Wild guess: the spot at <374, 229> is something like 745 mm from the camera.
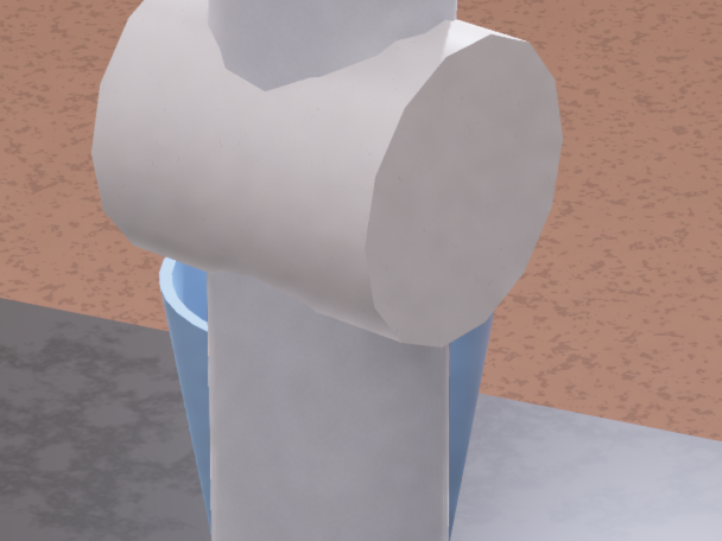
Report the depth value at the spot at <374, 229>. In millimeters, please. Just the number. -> 949
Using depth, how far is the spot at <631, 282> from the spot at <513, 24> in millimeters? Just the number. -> 449
